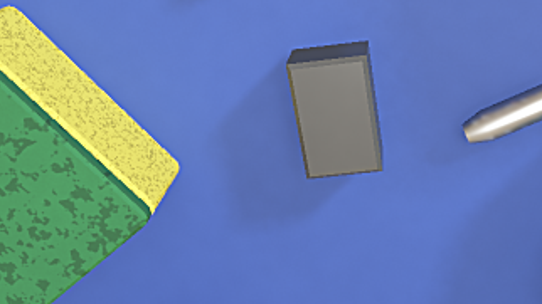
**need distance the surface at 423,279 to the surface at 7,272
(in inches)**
approx. 5.3 in

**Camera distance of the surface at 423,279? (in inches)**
approx. 10.3 in

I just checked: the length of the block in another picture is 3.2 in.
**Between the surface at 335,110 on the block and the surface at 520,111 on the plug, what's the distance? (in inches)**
approx. 2.2 in

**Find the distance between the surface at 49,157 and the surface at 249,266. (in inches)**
approx. 3.3 in

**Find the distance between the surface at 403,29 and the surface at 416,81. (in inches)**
approx. 0.7 in

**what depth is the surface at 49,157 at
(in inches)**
approx. 8.6 in

